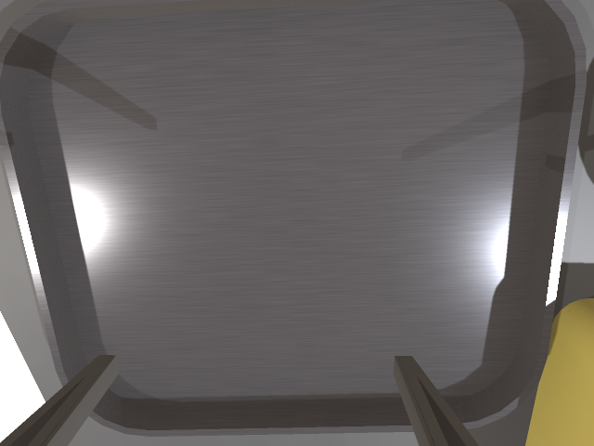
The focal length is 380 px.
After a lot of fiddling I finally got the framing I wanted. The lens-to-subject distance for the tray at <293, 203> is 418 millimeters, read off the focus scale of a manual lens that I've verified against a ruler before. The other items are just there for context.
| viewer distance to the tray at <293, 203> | 418 millimeters |
